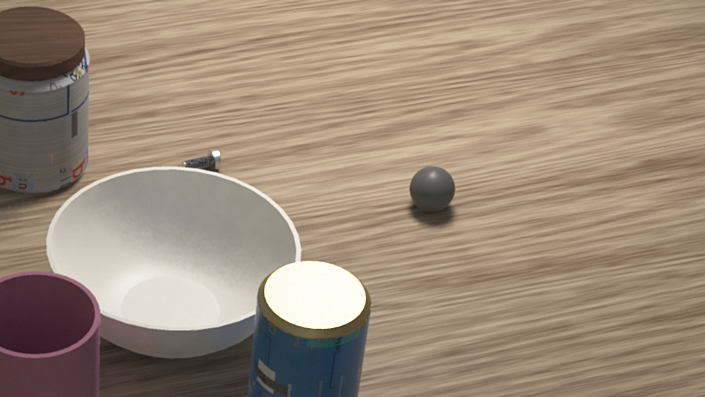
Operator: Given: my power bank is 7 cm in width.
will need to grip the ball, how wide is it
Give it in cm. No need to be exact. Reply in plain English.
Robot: Just about 3 cm.
